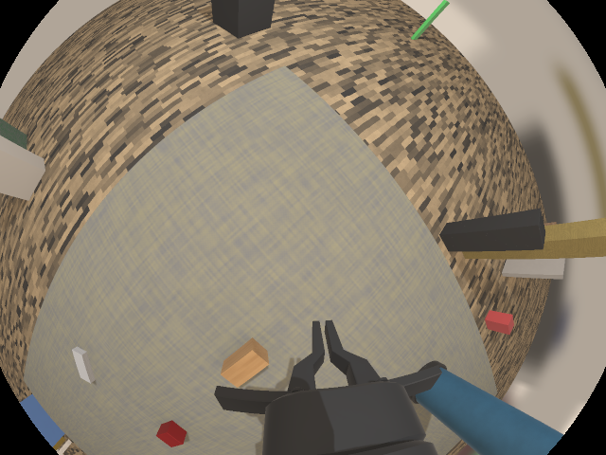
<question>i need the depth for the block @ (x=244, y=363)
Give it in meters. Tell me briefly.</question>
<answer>Around 0.18 m.</answer>
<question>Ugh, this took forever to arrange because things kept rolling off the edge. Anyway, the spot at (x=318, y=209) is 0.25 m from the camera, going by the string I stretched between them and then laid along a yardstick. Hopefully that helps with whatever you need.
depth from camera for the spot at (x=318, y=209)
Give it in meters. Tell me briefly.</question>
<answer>0.25 m, going by the figure you gave.</answer>
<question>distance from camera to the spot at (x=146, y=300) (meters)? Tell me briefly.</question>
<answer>It's 0.19 m away.</answer>
